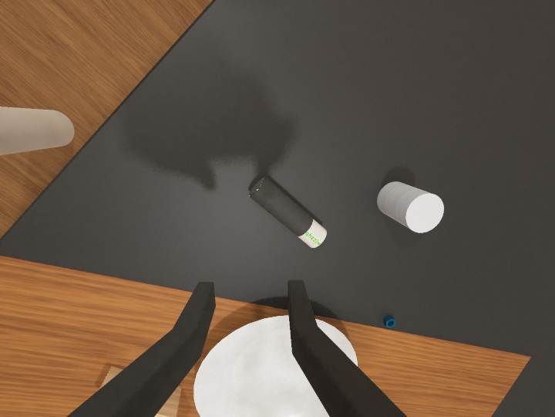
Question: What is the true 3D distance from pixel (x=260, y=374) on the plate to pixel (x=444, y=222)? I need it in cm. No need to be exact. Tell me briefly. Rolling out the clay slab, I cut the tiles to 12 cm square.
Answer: Just about 22 cm.

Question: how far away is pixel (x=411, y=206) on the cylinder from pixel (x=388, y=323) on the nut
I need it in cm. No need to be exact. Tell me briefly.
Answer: roughly 14 cm

